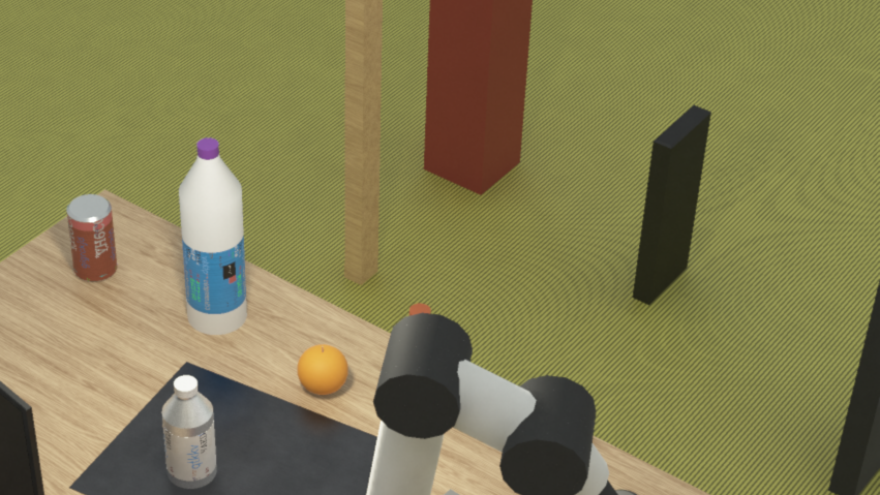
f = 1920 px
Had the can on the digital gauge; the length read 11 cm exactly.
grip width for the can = 5 cm
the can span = 11 cm
